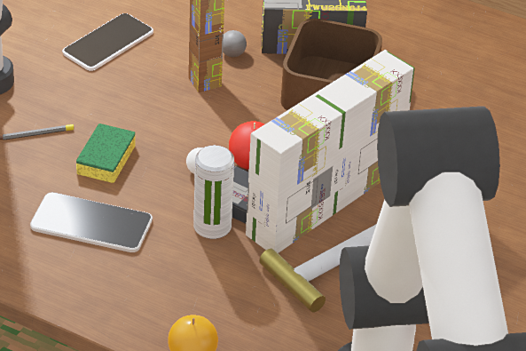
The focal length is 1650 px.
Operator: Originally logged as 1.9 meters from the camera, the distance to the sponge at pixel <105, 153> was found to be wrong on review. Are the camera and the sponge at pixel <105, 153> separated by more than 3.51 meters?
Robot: Nope.
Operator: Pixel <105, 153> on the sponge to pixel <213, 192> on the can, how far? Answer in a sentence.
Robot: The straight-line distance between pixel <105, 153> on the sponge and pixel <213, 192> on the can is 0.22 meters.
